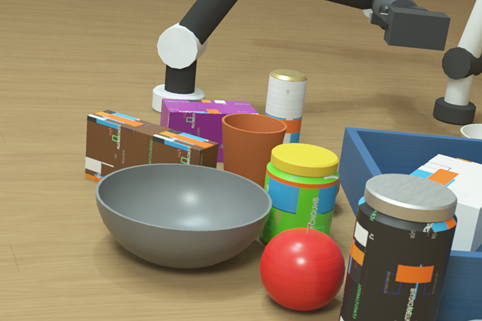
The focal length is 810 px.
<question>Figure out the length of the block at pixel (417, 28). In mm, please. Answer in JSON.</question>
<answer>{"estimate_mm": 94}</answer>
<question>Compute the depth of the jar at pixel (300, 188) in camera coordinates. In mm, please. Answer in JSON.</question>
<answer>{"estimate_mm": 876}</answer>
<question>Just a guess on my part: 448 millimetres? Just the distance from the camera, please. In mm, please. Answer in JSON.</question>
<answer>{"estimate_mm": 876}</answer>
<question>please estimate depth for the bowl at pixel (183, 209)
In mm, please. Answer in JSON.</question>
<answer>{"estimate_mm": 936}</answer>
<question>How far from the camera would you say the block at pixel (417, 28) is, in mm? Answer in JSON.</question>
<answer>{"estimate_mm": 1252}</answer>
